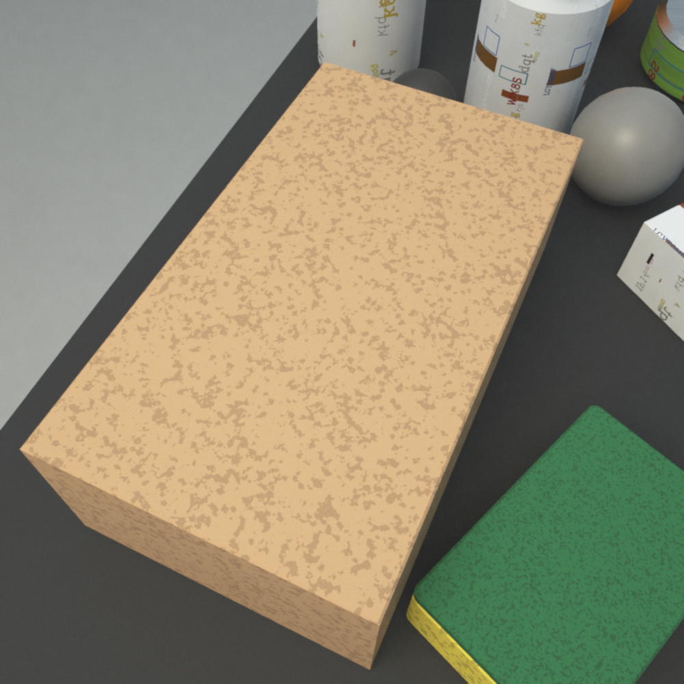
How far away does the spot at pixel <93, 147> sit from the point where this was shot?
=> 165.6 centimetres.
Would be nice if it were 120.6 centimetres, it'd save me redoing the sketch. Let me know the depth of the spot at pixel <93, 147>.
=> 165.6 centimetres.
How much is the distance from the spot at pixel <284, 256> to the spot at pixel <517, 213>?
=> 9.1 centimetres.
